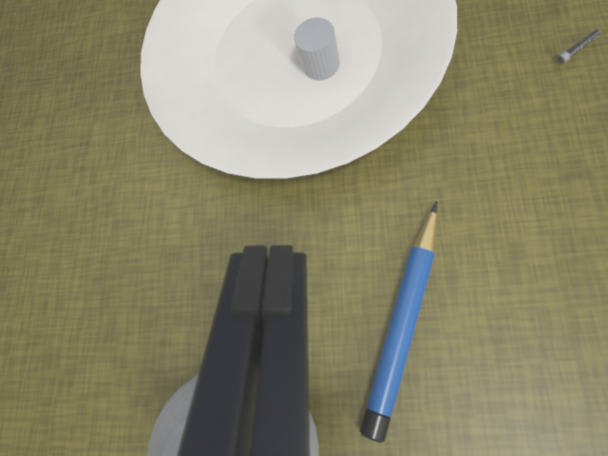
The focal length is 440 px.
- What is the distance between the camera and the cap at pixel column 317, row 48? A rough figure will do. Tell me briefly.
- It's about 9 inches away.
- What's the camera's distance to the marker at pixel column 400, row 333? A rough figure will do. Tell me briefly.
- Depth: 8 inches.
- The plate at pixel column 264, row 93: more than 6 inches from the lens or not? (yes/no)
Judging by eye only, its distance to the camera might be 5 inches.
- Yes
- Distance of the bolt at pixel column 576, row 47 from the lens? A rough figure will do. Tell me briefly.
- 9 inches.
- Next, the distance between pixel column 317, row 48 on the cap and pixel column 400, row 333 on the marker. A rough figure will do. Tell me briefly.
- I get 6 inches.
